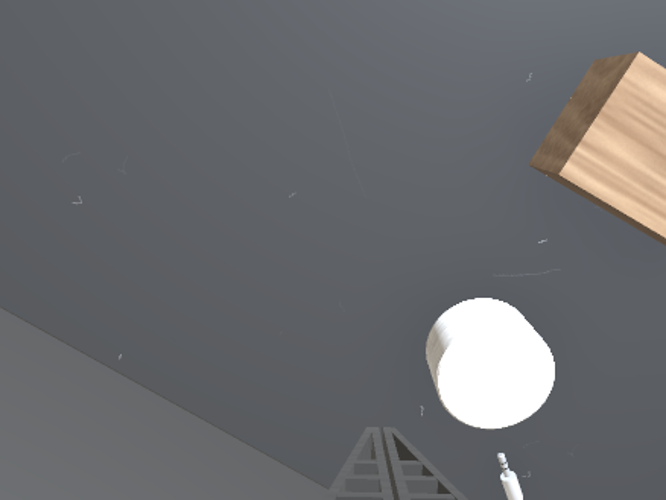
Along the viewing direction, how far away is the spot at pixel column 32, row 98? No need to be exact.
0.24 m.
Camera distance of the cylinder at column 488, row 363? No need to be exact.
0.23 m.
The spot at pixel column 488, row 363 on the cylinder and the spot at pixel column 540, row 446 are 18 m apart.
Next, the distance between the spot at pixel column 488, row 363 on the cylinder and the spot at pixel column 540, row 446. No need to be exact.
That 18 m doesn't fit this picture. I'd estimate 0.08 m.
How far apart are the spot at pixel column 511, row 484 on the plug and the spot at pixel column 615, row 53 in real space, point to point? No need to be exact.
0.2 m.
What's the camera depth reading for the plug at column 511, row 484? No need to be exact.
0.27 m.
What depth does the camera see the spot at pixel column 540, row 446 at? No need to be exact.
0.28 m.
